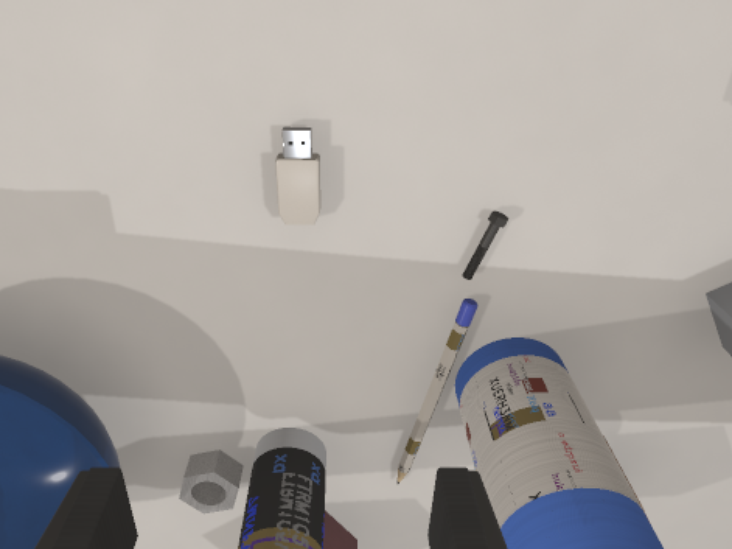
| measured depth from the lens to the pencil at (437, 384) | 11.8 inches. |
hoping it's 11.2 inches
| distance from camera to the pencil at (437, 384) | 11.8 inches. |
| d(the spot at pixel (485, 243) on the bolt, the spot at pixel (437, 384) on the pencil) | 3.3 inches. |
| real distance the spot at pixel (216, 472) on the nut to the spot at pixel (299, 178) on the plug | 7.1 inches. |
